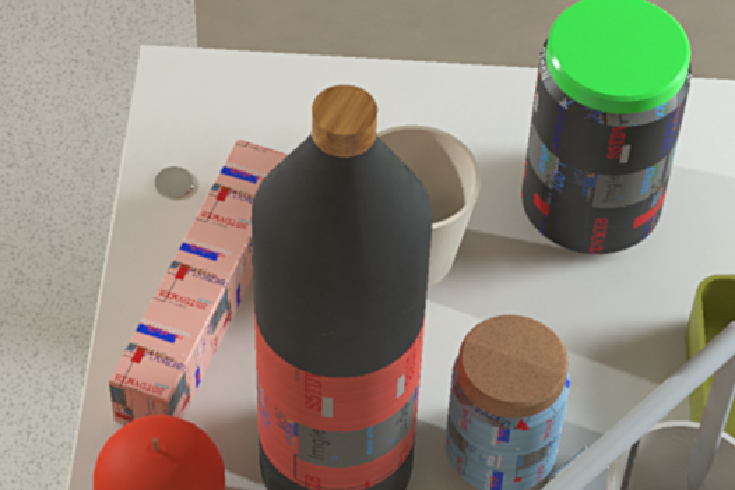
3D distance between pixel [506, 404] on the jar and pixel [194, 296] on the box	20.7 centimetres
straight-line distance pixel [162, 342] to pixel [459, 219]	18.5 centimetres
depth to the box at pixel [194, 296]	118.7 centimetres
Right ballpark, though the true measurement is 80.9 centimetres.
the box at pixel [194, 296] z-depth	80.9 centimetres
